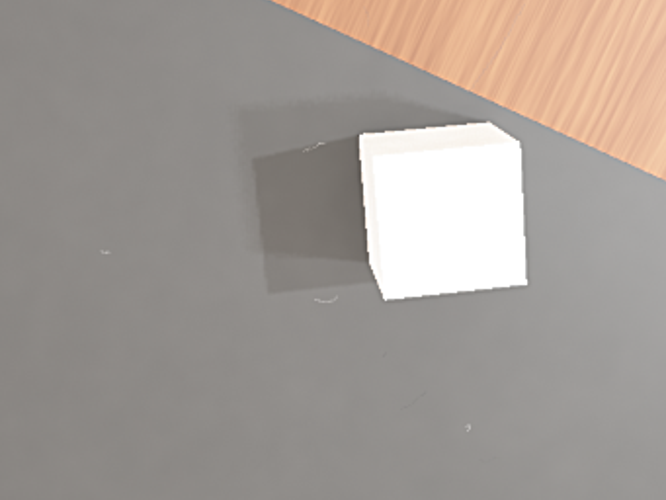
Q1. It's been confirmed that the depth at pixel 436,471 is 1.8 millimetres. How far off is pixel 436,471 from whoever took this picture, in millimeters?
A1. It looks closer to 451 millimetres, so I'd double-check that 1.8 millimetres.

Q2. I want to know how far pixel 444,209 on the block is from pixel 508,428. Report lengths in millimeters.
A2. approx. 118 millimetres

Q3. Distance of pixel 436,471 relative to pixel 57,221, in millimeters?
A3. approx. 177 millimetres

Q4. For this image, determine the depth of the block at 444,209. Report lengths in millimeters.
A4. approx. 374 millimetres

